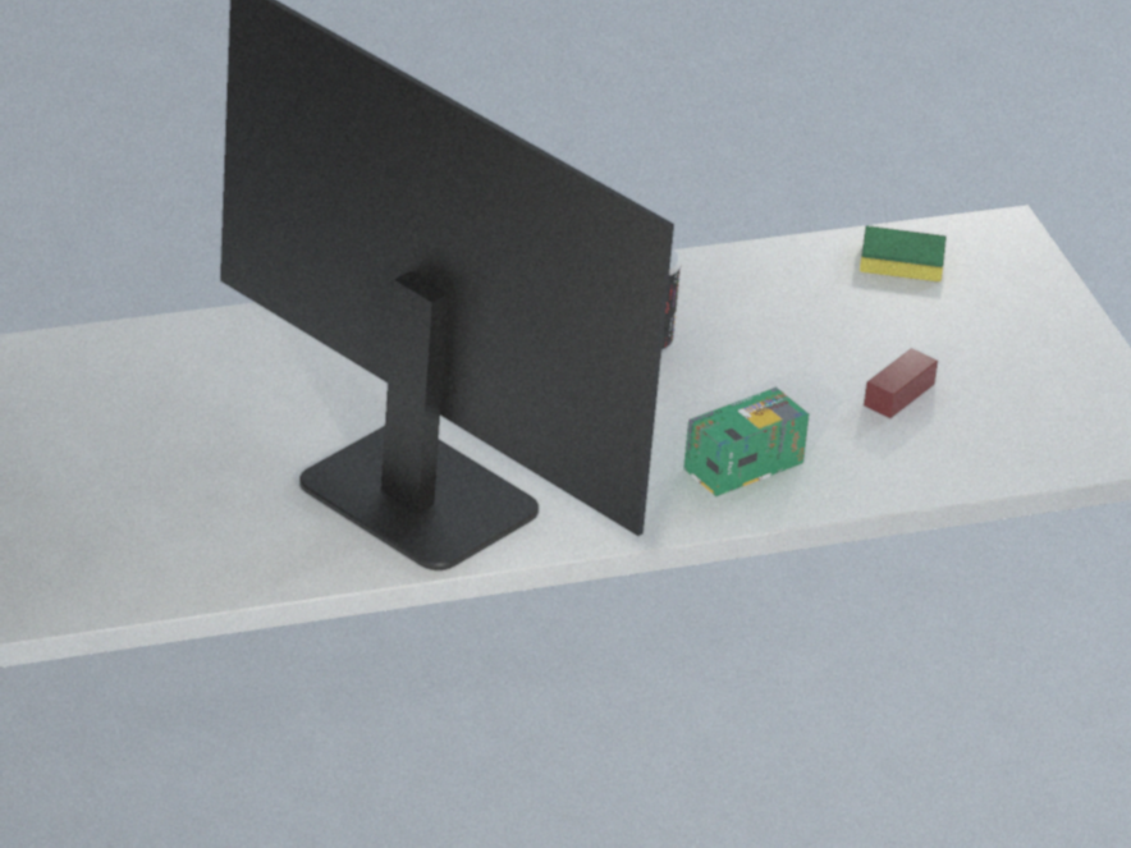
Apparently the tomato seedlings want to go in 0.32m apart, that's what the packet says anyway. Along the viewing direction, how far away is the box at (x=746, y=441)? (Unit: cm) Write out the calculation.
Real span ≈ 8.7 cm
Edges: (732, 404), (761, 479)
Apparent span = √((761 - 732)² + (479 - 404)²) = 80 px
Focal length ≈ 4790 px
Distance = focal length × real span / apparent span = 4790 × 8.7 / 80 = 520.9 cm
